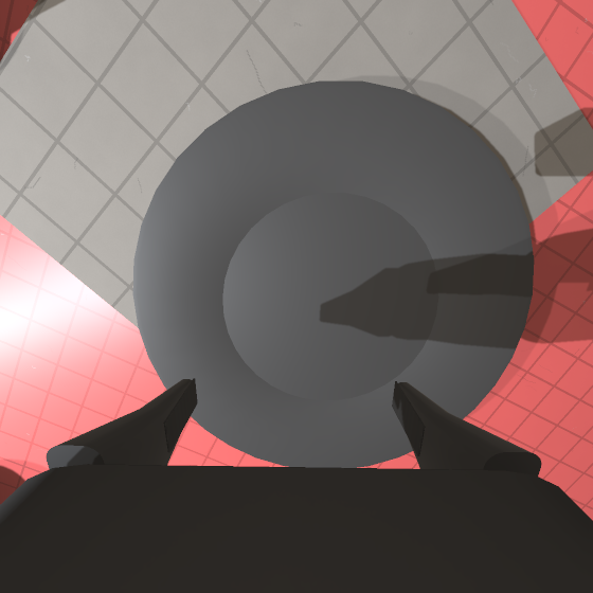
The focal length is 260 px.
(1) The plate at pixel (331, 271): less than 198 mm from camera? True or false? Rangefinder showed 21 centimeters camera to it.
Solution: false
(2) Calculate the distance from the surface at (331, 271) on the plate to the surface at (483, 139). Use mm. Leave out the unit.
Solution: 147
